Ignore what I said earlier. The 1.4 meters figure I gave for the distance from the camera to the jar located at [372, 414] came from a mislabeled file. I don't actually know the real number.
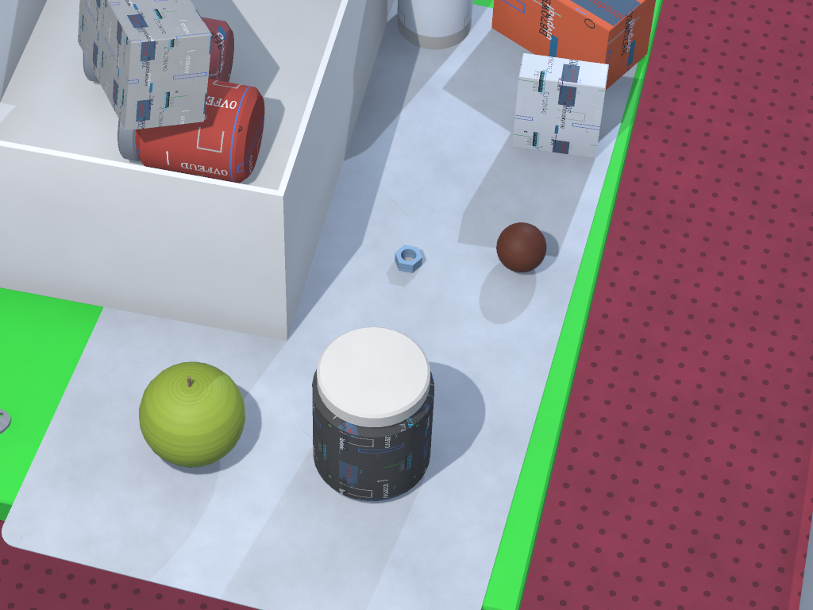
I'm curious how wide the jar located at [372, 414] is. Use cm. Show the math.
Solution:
Distance ≈ 150.9 cm
Edge pixels: (313, 413), (432, 413)
Span in the image = 432 − 313 = 119 px
Focal length ≈ 2130 px
Physical span = distance × span in the image ÷ focal length = 150.9 × 119 ÷ 2130 = 8.4 cm
